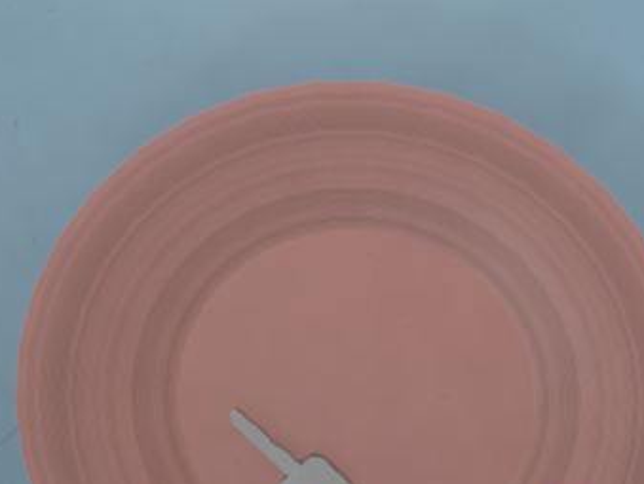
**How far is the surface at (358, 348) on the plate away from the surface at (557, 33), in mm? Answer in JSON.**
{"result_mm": 120}

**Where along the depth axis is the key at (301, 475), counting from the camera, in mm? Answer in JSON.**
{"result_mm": 240}

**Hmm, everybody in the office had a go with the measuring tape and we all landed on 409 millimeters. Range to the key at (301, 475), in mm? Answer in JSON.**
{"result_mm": 409}

